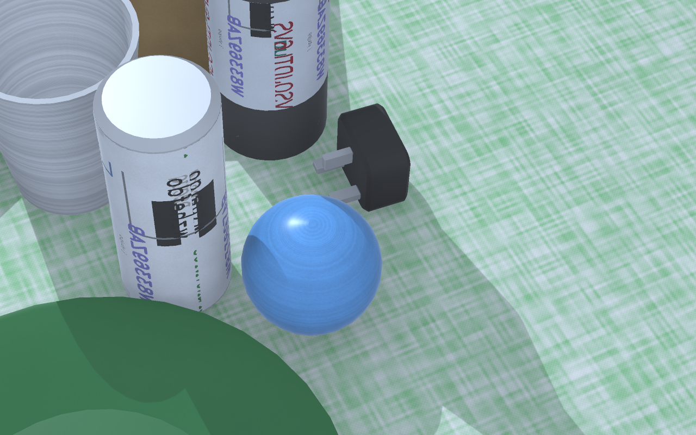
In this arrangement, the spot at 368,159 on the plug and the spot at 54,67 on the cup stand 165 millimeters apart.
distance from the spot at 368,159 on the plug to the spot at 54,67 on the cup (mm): 165
